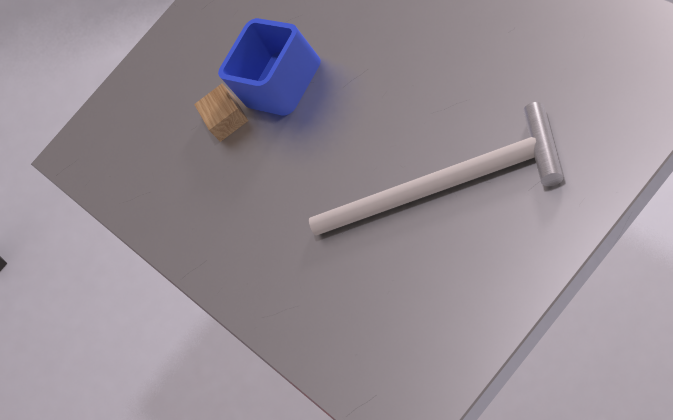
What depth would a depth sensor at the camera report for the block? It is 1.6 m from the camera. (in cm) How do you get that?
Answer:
Depth ≈ 160.0 cm (given)
So the depth is 160.0 cm.
